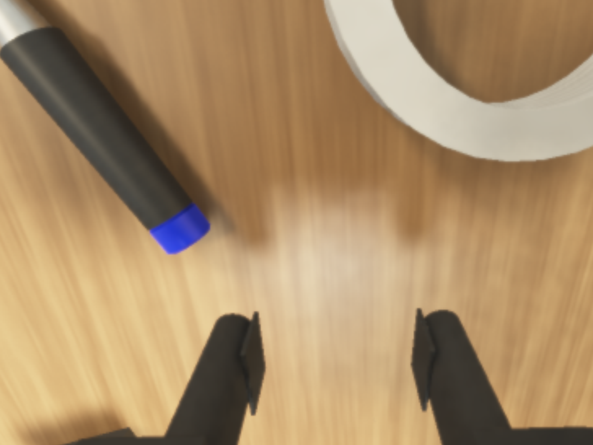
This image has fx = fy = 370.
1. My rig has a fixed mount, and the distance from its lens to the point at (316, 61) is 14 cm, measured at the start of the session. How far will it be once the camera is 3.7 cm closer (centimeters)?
10.3
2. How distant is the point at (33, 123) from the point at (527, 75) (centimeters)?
18.9
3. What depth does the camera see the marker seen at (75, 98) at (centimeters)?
13.3
